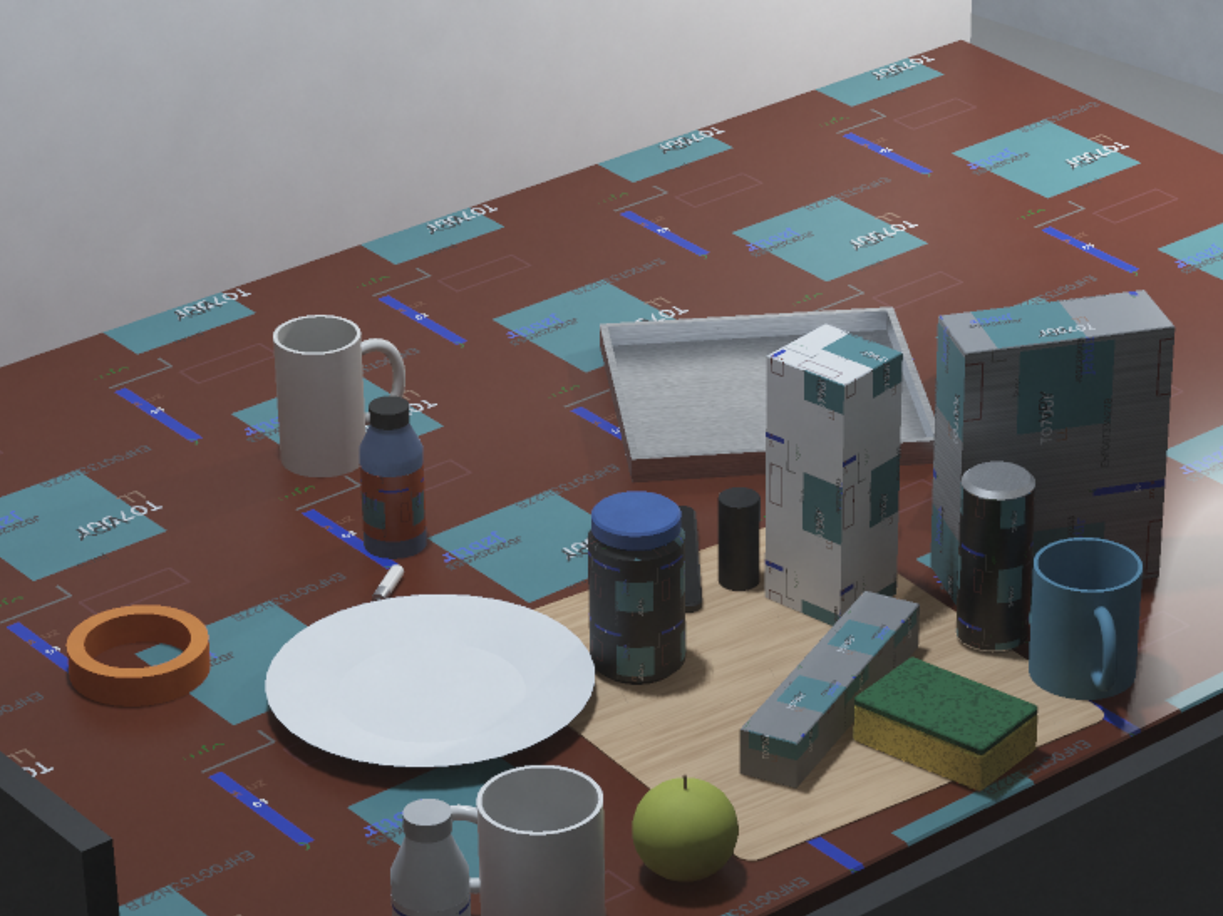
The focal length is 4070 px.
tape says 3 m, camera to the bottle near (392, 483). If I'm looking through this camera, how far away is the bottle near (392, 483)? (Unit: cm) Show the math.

Depth ≈ 300.0 cm (from the question)
So the depth is 300.0 cm.
